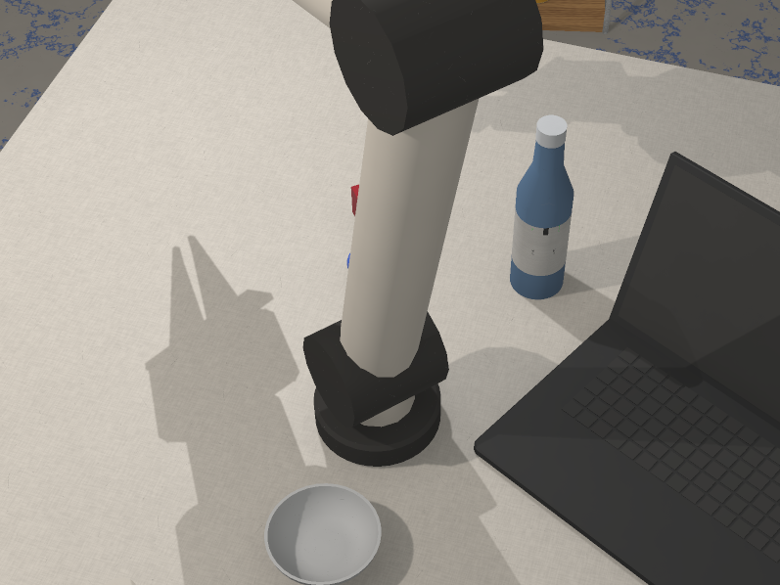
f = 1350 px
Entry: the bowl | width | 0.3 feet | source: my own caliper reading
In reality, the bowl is 0.3 feet wide.
